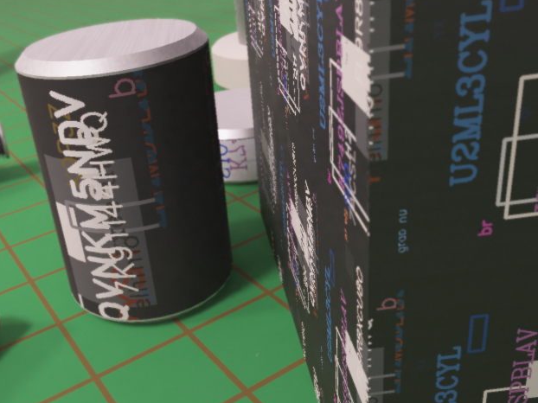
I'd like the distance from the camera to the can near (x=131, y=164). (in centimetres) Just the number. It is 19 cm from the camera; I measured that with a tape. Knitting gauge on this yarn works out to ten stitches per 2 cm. 19
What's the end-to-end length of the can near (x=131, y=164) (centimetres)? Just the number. 11
